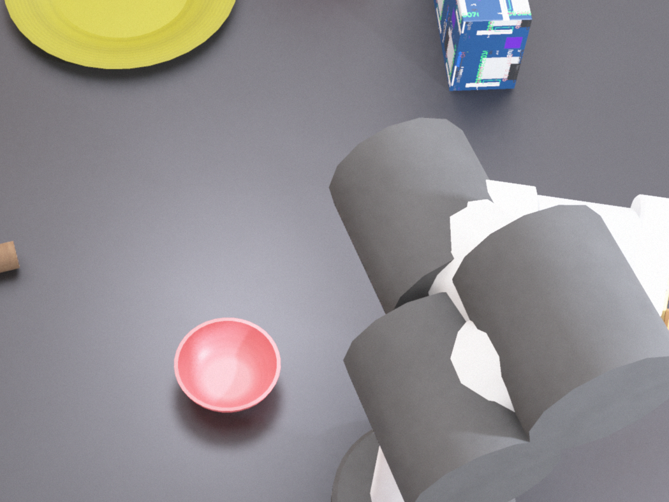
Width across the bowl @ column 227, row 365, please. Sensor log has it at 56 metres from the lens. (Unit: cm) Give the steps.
56 metres can't be right, so I'll go by the picture.
Depth ≈ 111.3 cm
Endpoints: (192, 399), (262, 329)
Size in pixels = √((262 − 192)² + (399 − 329)²) = 99 px
Focal length ≈ 1330 px
Real size = depth × size in pixels / focal length = 111.3 × 99 / 1330 = 8.3 cm
